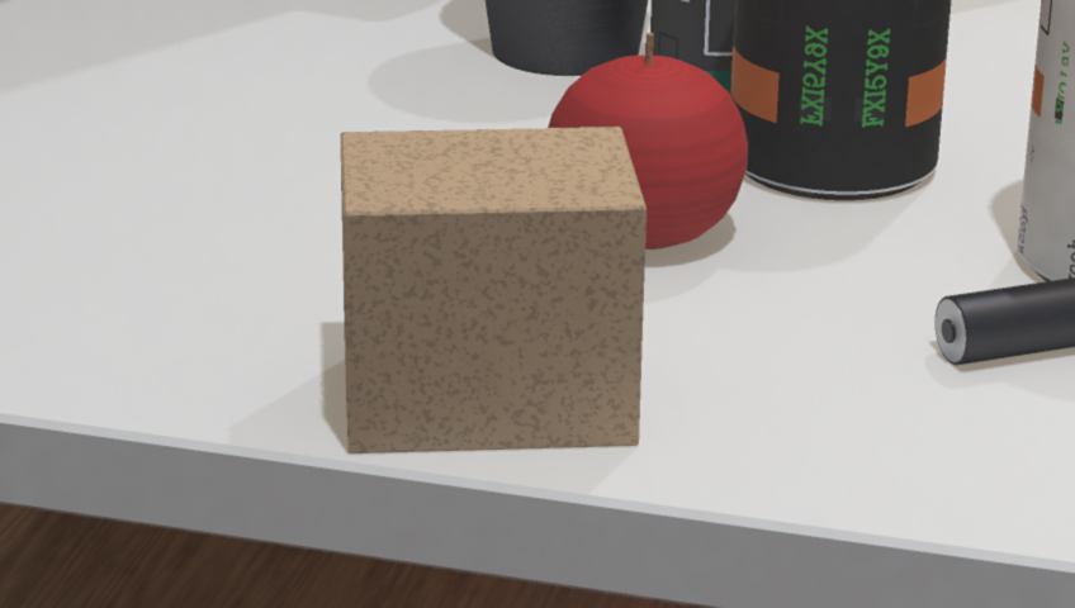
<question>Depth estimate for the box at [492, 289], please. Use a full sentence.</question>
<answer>Measured from the camera, the box at [492, 289] is 703 millimeters away.</answer>
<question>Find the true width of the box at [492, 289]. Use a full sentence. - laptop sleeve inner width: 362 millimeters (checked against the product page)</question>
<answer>In reality, the box at [492, 289] is 81 millimeters wide.</answer>
